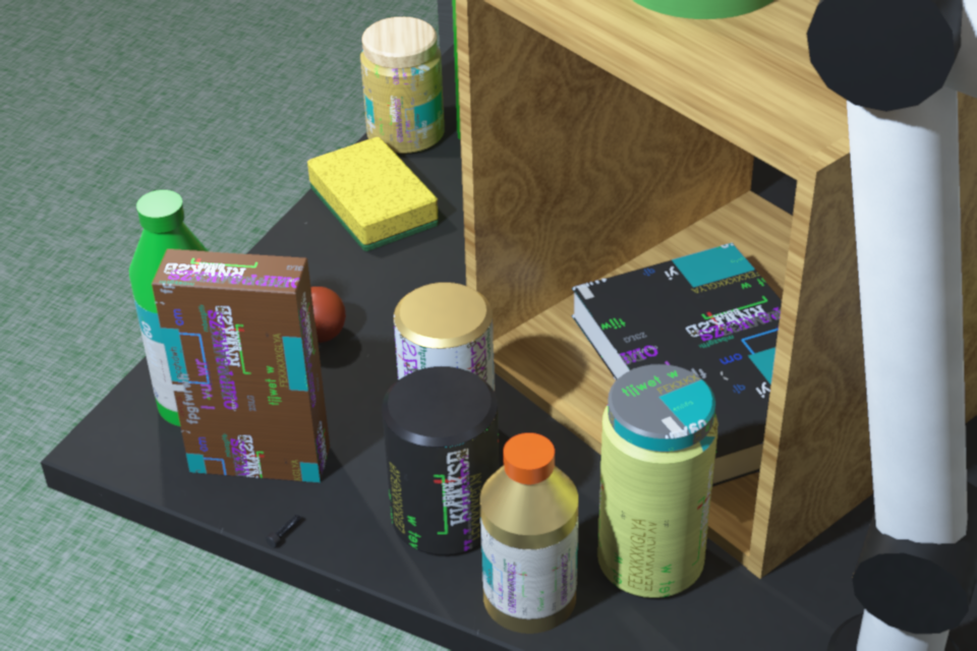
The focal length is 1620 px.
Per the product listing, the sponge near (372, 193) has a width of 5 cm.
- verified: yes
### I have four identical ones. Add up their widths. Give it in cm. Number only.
20

